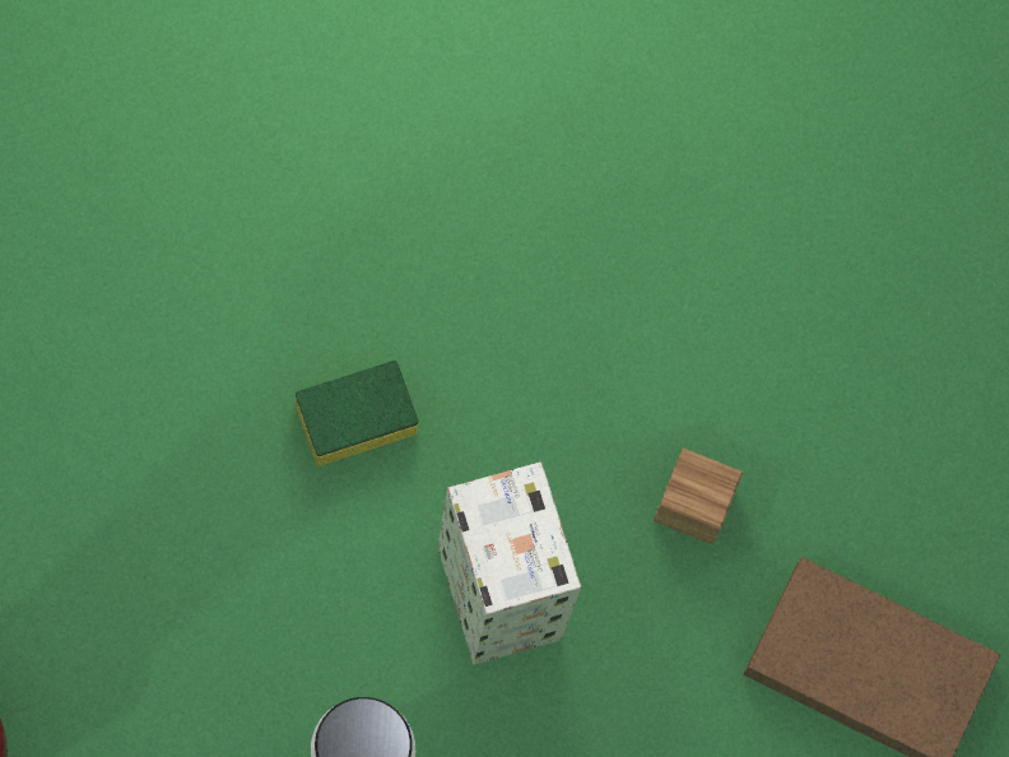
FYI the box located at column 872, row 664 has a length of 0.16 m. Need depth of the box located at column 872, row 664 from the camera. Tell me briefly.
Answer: Depth: 2.09 m.
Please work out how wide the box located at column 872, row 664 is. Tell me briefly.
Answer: 0.1 m
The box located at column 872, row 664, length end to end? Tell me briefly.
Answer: It's 0.16 m long.
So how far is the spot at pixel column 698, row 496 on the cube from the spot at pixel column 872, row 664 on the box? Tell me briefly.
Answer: It comes to 0.17 m.
